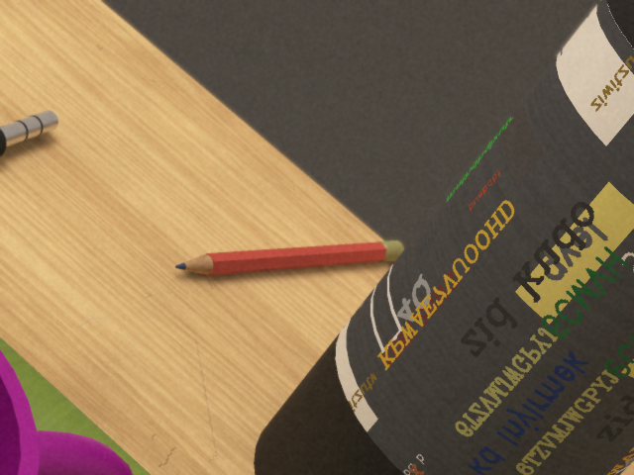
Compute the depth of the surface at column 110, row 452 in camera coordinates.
Depth: 25.2 cm.
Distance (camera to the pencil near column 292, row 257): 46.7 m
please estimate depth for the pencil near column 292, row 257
About 46.7 cm, going by the photo. Is 46.7 m a typo?
